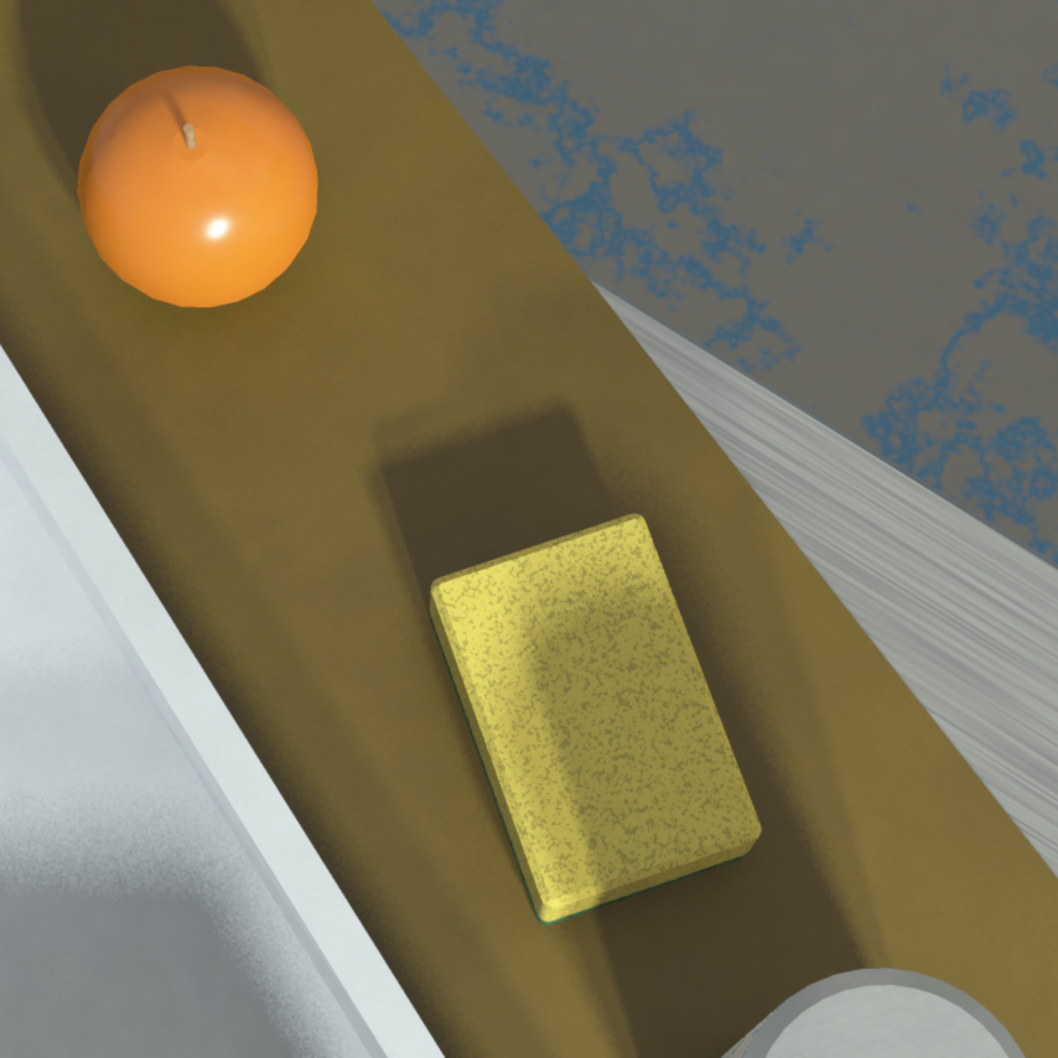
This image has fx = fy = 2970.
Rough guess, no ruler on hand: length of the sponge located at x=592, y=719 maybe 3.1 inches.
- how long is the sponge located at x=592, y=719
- It comes to about 3.5 inches.
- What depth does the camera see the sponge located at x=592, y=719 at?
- That's 28.7 inches.
